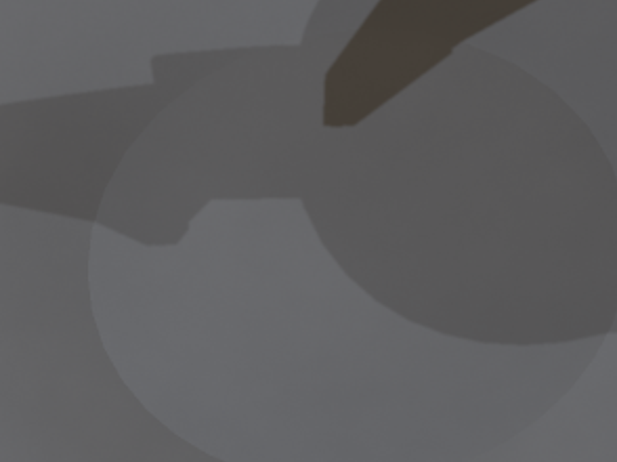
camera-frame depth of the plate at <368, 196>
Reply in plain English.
Measured from the camera, the plate at <368, 196> is 7.4 in away.

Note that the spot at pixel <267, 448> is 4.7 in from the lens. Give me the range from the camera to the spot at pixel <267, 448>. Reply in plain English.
The camera is separated from the spot at pixel <267, 448> by 4.7 in.

